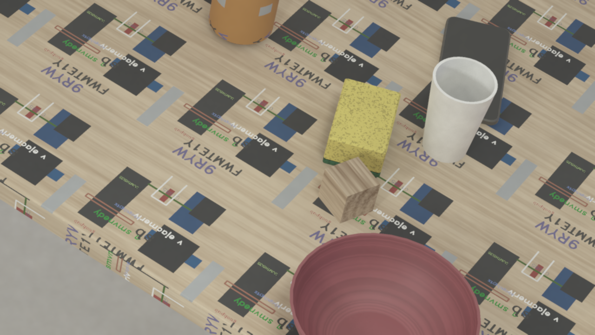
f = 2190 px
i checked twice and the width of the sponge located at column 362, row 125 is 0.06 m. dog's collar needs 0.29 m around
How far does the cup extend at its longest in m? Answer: 0.11 m
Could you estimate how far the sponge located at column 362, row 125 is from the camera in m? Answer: 2.21 m
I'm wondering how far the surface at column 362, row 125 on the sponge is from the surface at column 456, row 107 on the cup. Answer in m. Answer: 0.1 m
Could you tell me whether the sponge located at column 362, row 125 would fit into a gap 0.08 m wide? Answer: yes
